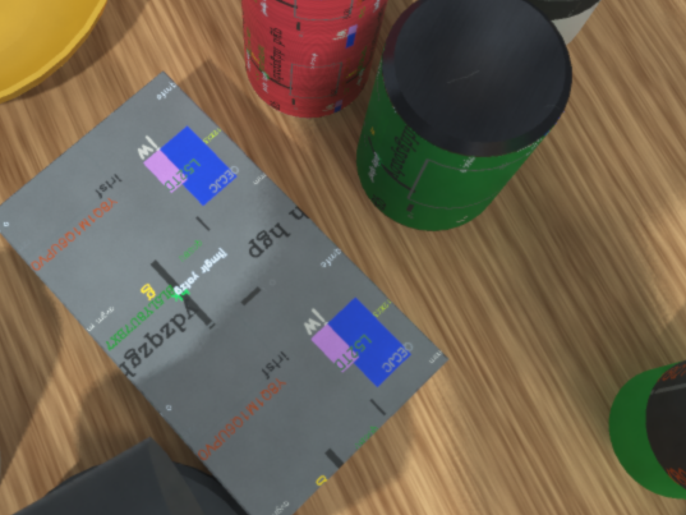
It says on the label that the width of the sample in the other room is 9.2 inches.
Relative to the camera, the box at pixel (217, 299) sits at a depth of 13.5 inches.
